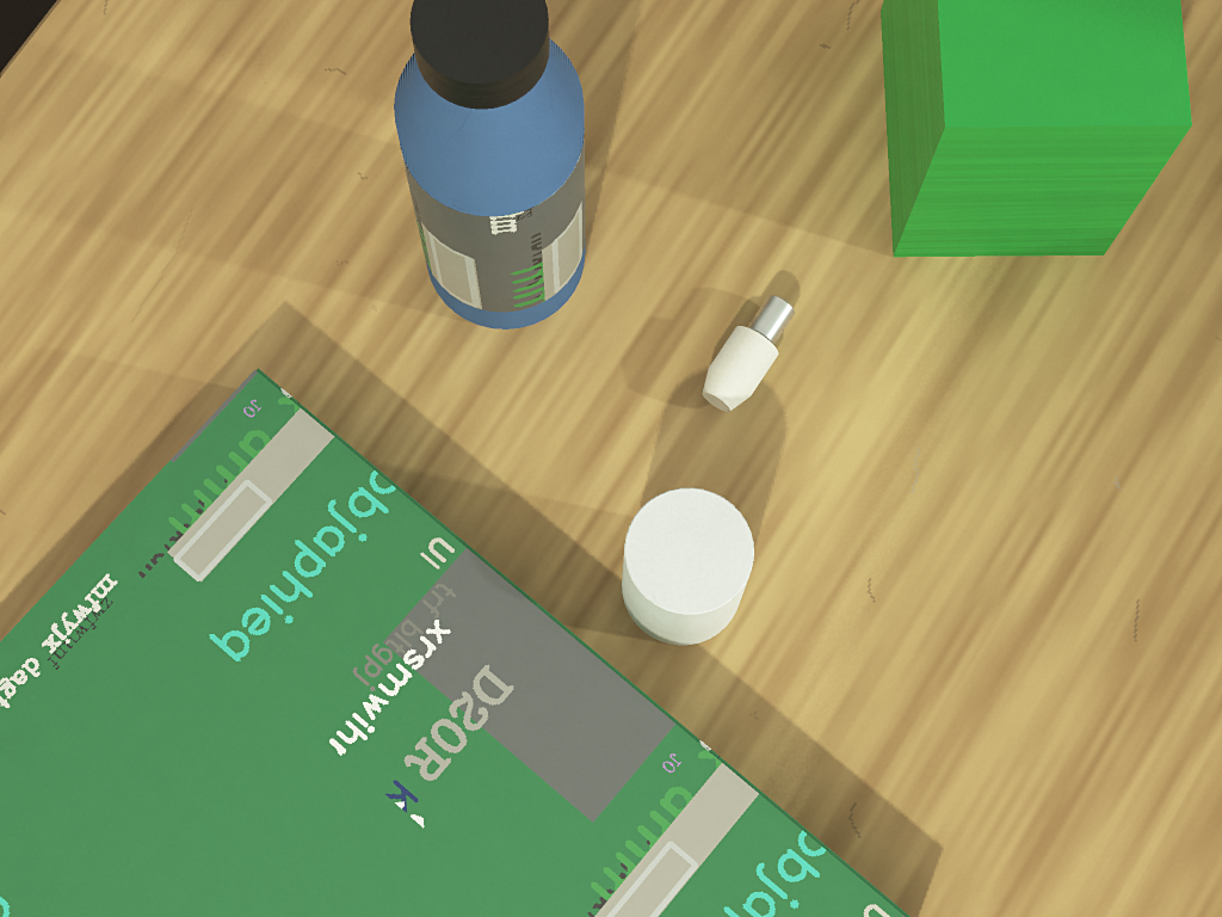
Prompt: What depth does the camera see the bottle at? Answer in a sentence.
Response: That's 47.2 cm.

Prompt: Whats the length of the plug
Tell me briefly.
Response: around 3.6 cm

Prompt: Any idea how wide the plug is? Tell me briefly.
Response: Approximately 1.4 cm.

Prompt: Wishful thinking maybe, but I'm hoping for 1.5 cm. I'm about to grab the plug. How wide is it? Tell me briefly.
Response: 1.4 cm or so.

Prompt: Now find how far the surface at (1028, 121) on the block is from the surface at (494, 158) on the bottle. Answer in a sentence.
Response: My estimate is 13.1 cm.

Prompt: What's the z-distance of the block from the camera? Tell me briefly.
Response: About 49.9 cm from the camera.

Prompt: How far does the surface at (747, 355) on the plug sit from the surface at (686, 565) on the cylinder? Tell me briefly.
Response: 7.5 cm or so.

